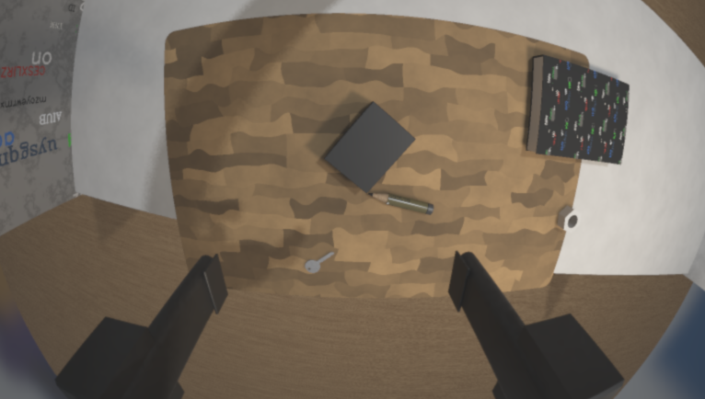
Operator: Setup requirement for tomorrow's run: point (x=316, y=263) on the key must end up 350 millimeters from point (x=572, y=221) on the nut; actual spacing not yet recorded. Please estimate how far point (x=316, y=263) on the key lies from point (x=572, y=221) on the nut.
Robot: 443 millimeters
